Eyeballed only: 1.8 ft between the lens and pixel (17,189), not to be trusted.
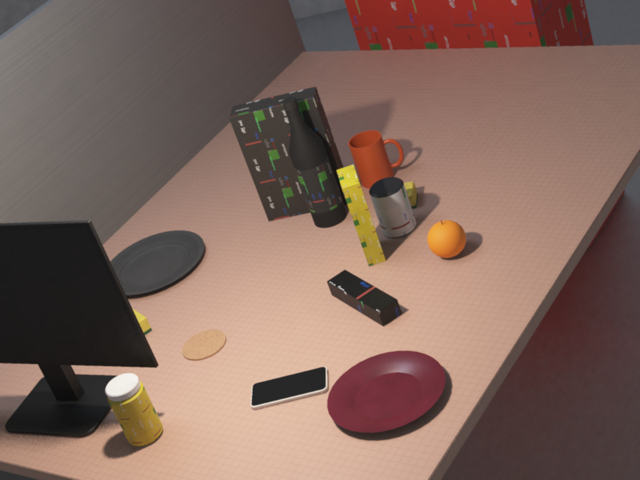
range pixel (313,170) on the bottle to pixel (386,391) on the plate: 2.1 ft
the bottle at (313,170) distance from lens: 9.1 ft
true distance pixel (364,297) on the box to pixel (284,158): 1.6 ft
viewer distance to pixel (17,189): 9.5 ft
